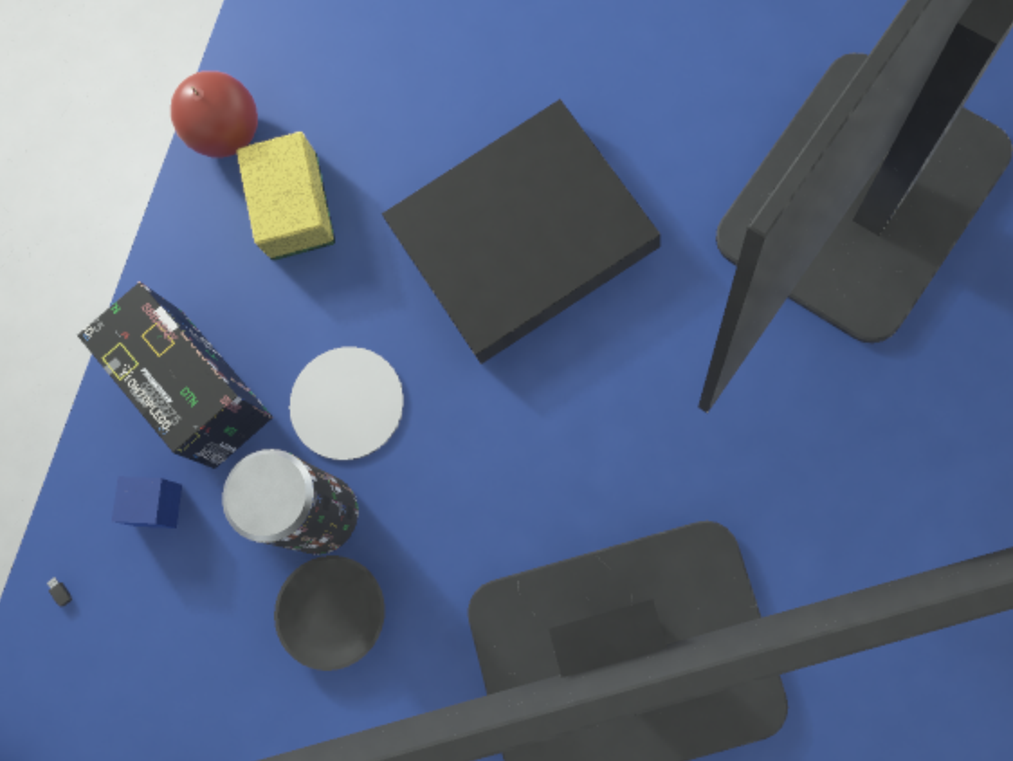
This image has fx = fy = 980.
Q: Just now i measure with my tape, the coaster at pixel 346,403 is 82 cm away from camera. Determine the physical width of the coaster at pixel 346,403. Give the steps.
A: Distance ≈ 82.0 cm (from the question)
Opposite edges: (291, 403), (402, 403)
Span in pixels = 402 - 291 = 111 px
Real span = distance · span in pixels / focal length = 82.0 · 111 / 980 = 9.3 cm
